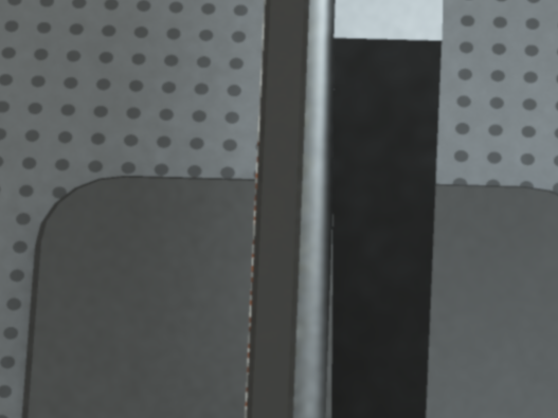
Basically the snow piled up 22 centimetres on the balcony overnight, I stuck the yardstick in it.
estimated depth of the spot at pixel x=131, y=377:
133 centimetres
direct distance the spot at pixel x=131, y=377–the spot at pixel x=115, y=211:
6 centimetres
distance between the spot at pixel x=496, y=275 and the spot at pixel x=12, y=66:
17 centimetres
